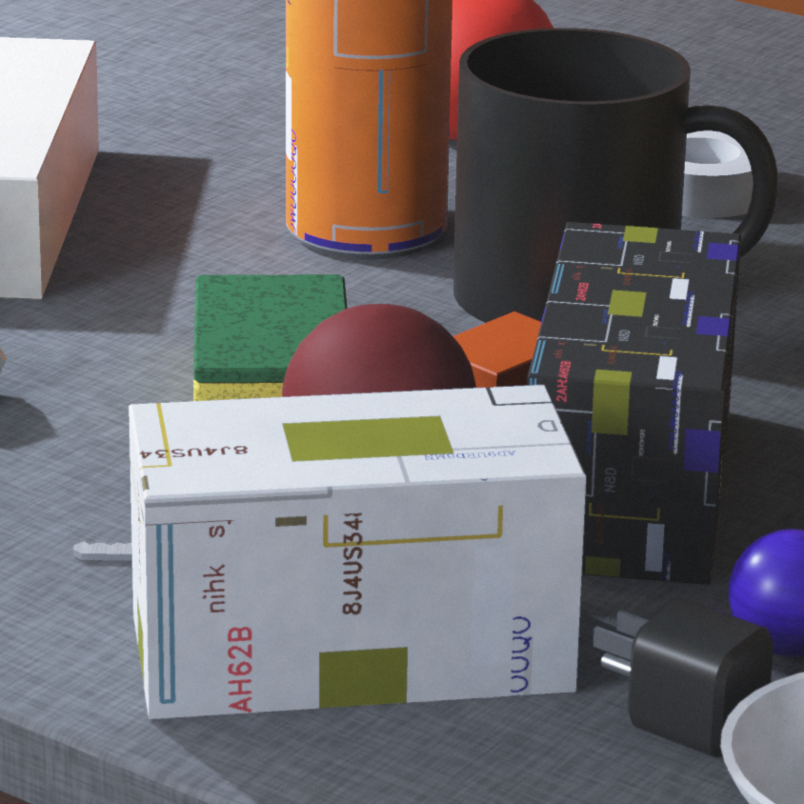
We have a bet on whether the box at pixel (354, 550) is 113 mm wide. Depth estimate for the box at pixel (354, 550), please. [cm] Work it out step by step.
Actual size ~ 9.6 cm
Opposite edges: (352, 395), (367, 705)
Size in the image = sqrt((367 - 352)**2 + (705 - 395)**2) = 310 px
Focal length ~ 3150 px
Distance from the camera = focal length * actual size / size in the image = 3150 * 9.6 / 310 = 97.5 cm
